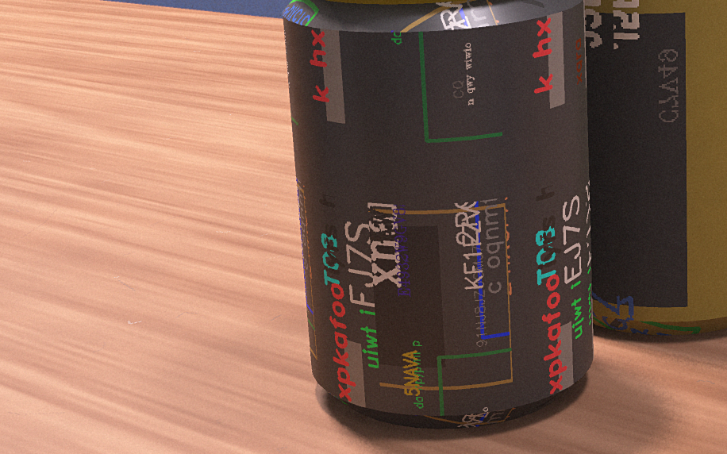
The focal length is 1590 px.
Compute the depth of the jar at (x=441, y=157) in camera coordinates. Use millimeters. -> About 335 mm.
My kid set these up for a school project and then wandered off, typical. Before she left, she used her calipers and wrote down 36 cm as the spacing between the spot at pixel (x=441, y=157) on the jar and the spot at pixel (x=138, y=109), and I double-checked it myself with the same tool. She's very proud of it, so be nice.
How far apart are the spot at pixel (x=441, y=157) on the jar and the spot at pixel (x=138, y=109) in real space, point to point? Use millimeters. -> 360 mm.
